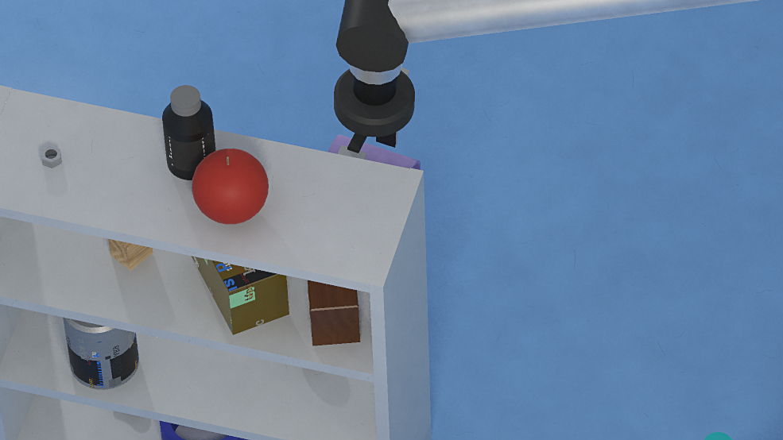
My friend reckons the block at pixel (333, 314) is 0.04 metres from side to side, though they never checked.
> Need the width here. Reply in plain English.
The width across the block at pixel (333, 314) works out to 0.05 metres.
